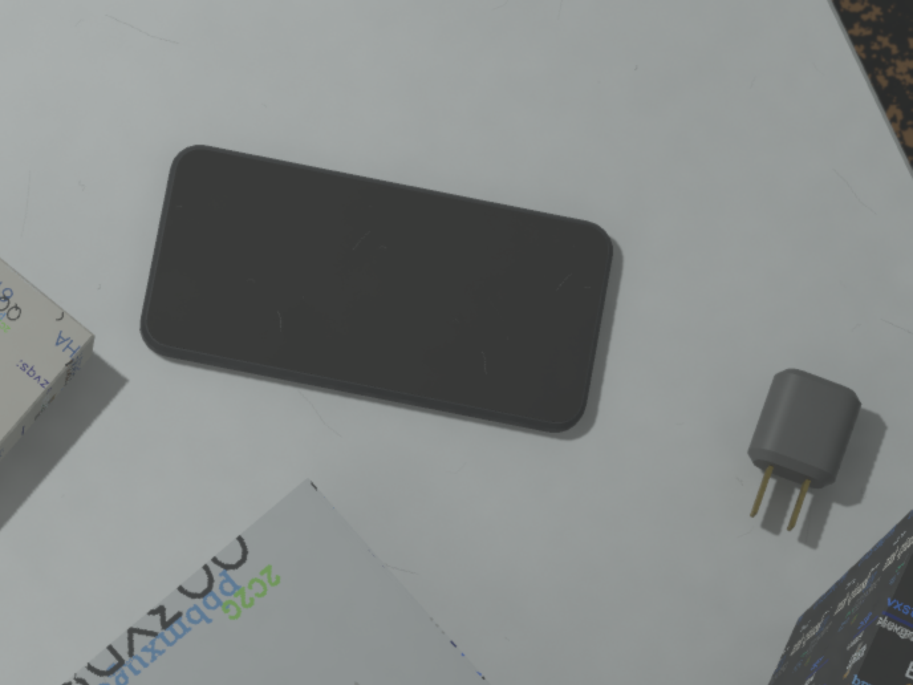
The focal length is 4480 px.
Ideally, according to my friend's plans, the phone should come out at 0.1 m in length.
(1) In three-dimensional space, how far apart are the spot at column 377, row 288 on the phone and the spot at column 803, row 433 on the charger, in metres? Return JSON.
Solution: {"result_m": 0.14}
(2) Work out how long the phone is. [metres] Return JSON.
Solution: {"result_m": 0.15}
